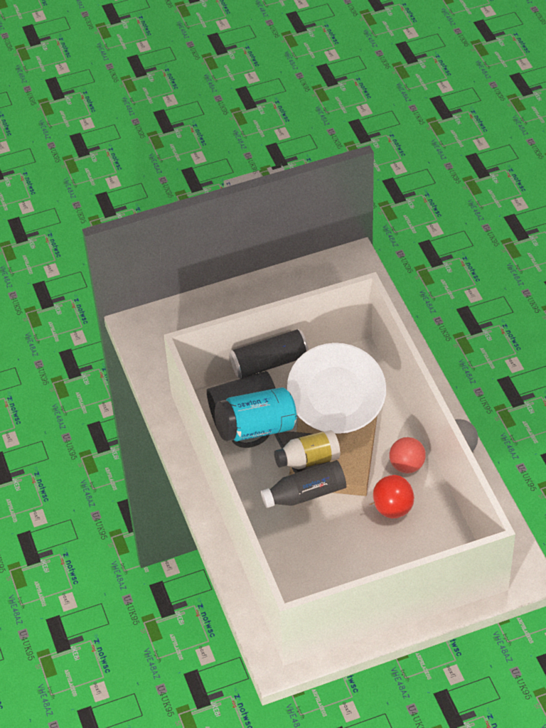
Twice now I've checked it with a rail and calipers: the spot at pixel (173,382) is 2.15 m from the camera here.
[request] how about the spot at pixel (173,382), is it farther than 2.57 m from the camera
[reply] no
